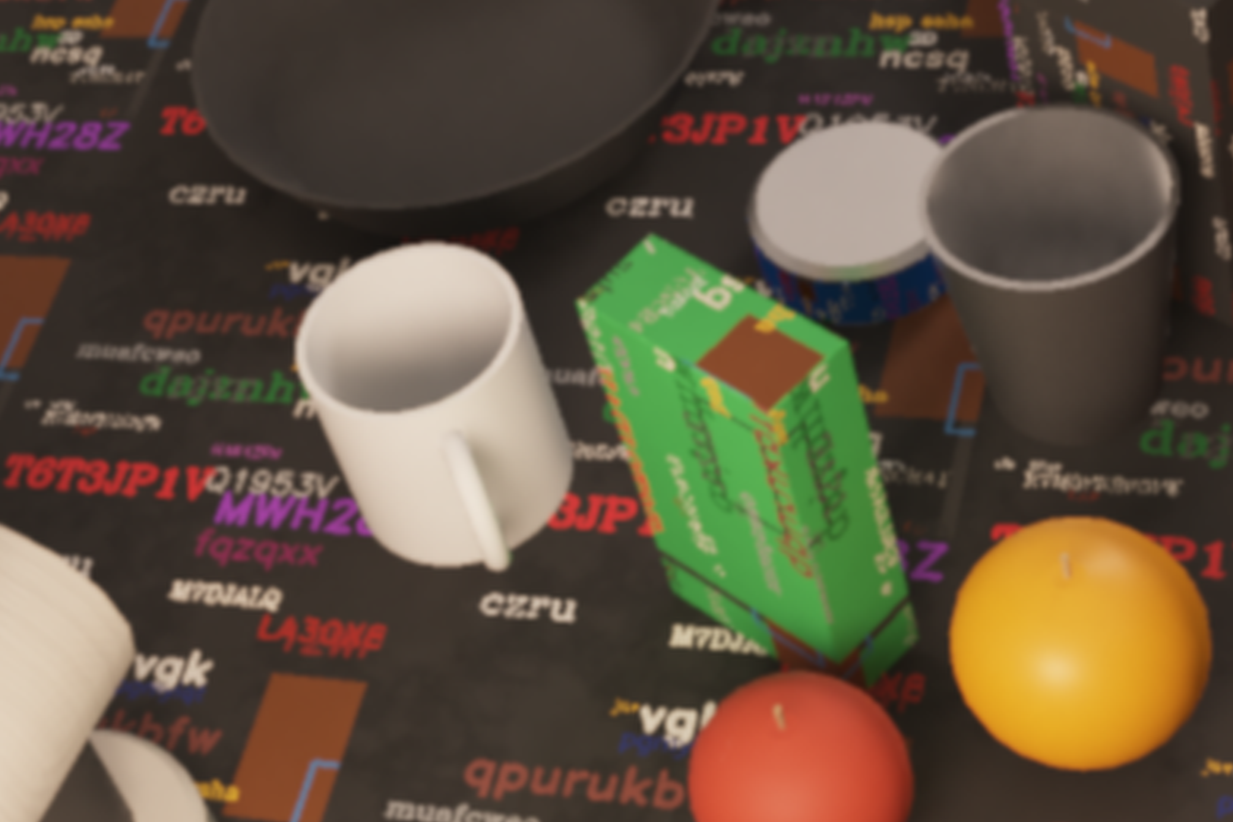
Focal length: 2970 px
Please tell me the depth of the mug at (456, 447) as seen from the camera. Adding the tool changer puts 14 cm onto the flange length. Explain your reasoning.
Actual size ≈ 8.3 cm
Endpoints: (337, 450), (544, 373)
Size in the image = √((544 - 337)² + (450 - 373)²) = 221 px
Distance = focal length · actual size / size in the image = 2970 · 8.3 / 221 = 111.5 cm
